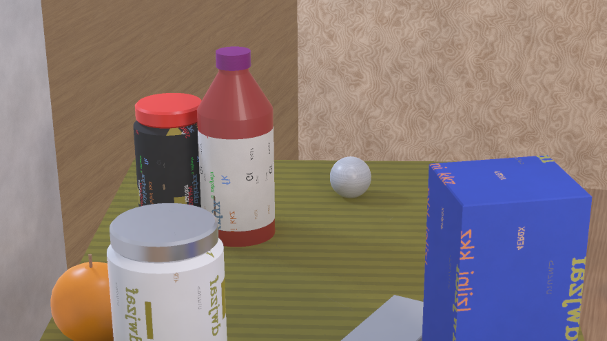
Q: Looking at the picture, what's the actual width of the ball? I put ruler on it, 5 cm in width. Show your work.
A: Actual size = 5.0 cm (from the question)
No estimate is needed, so the answer is 5.0 cm.
